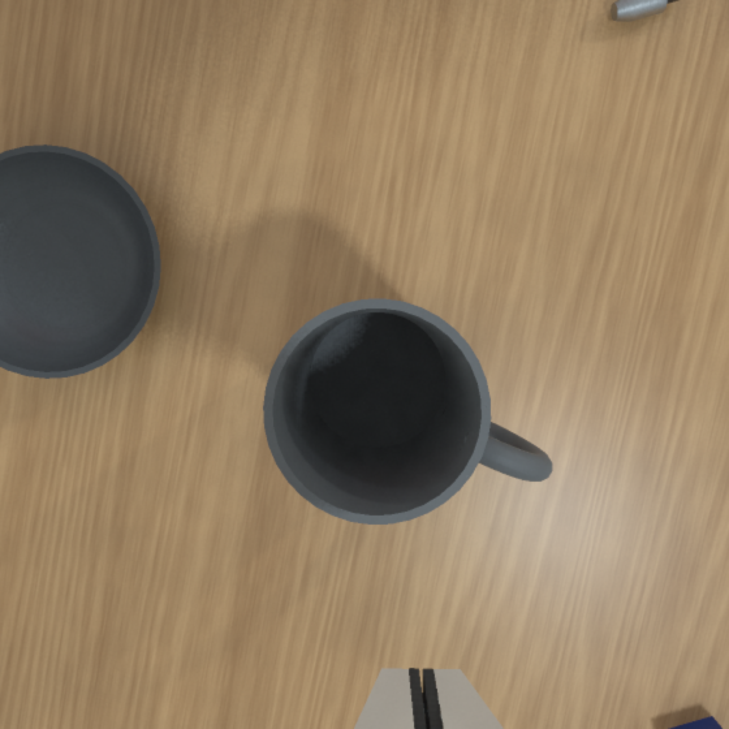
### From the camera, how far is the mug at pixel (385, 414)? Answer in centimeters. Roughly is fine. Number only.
31

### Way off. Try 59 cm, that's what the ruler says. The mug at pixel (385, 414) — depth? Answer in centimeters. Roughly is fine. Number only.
59

